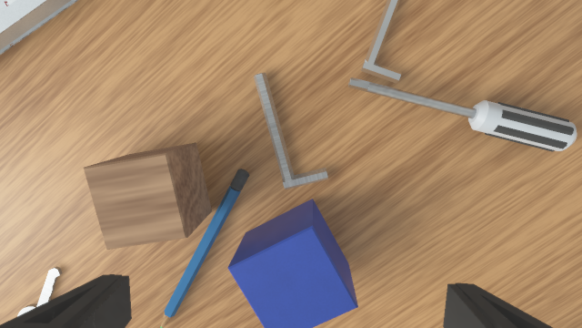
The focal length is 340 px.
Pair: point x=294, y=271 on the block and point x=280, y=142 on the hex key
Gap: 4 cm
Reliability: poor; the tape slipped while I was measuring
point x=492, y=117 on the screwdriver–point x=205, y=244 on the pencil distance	17 cm
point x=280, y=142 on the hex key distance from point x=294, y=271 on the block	7 cm
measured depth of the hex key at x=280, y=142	19 cm
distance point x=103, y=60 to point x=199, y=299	15 cm
